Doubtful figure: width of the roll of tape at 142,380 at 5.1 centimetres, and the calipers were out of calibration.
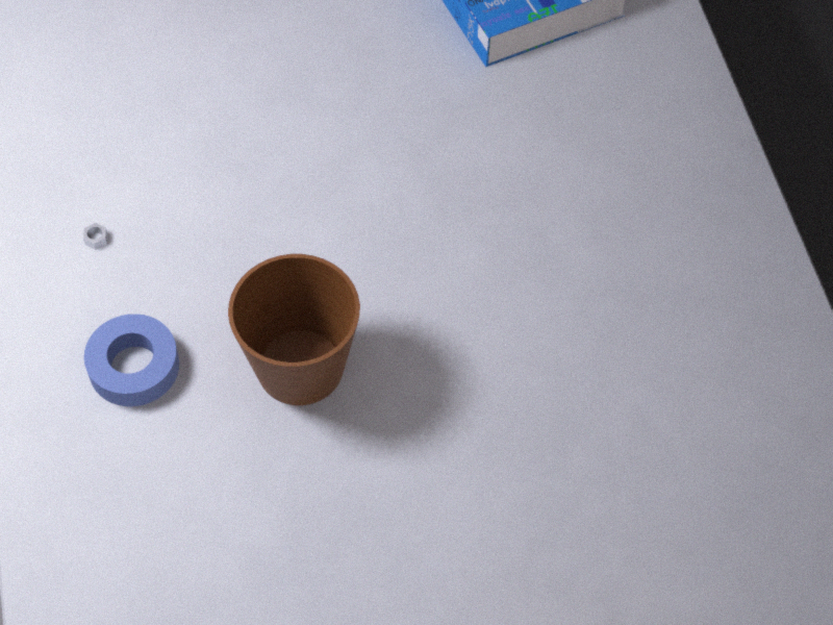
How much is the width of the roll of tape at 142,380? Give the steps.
Depth ~ 102.6 cm
Endpoints: (89, 374), (175, 345)
Apparent span = sqrt((175 - 89)**2 + (374 - 345)**2) = 91 px
Focal length ~ 1500 px
Physical span = depth * apparent span / focal length = 102.6 * 91 / 1500 = 6.2 cm
